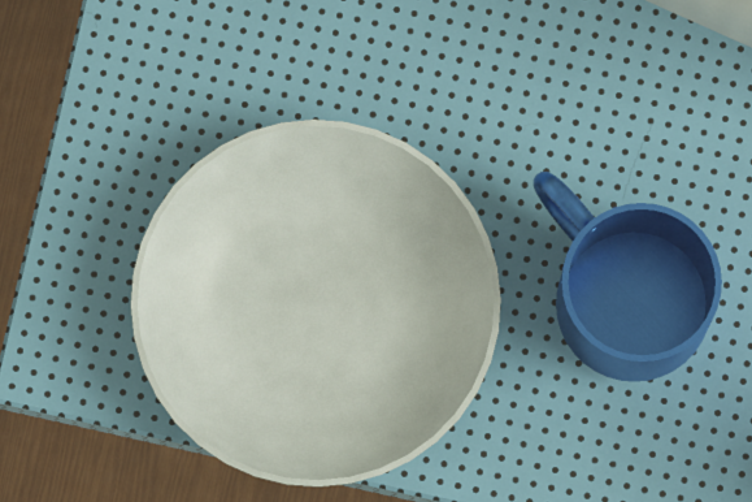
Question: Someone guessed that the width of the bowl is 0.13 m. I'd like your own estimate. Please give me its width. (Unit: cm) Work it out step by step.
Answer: Depth ≈ 286.5 cm
Endpoints: (152, 384), (480, 220)
Size in pixels = √((480 − 152)² + (384 − 220)²) = 367 px
Focal length ≈ 5980 px
Physical size = depth × size in pixels ÷ focal length = 286.5 × 367 ÷ 5980 = 17.6 cm
